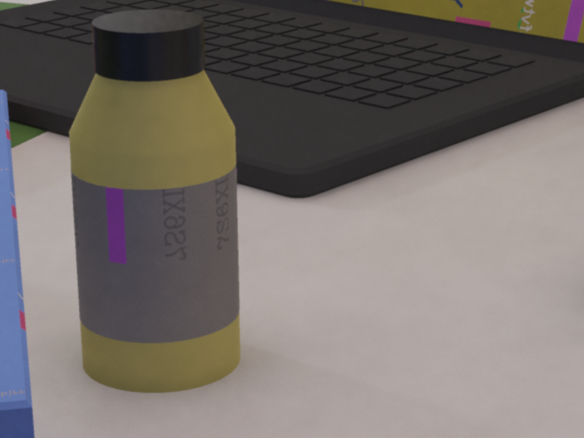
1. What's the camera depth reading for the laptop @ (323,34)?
0.805 m
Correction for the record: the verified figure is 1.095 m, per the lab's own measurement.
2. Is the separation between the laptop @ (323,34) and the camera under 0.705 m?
No
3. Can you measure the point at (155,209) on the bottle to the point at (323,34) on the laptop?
0.542 m
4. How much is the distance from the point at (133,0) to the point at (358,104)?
0.346 m
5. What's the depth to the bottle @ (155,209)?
0.572 m
